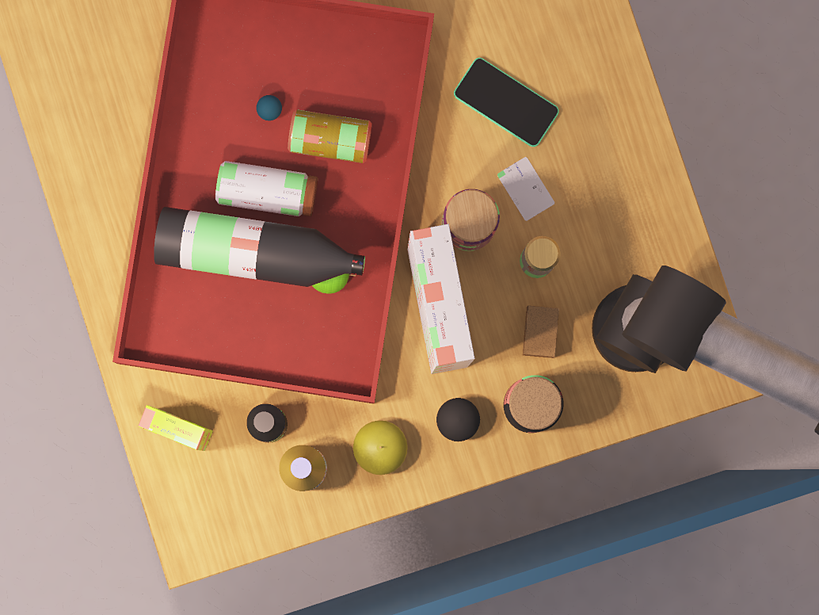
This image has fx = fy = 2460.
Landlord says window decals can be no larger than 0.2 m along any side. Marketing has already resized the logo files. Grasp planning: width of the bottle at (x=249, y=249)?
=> 0.09 m
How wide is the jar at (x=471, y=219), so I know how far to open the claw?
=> 0.08 m
